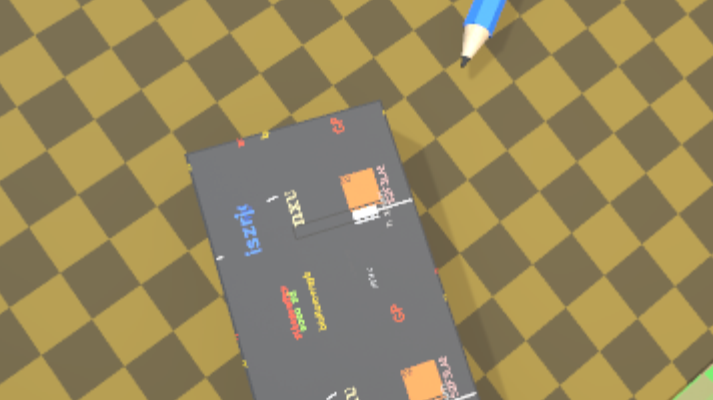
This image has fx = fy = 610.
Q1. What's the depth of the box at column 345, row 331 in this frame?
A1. 16 cm

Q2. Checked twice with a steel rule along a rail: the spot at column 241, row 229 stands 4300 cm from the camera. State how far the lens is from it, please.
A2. About 16 cm, going by the photo. Is 4300 cm a typo?

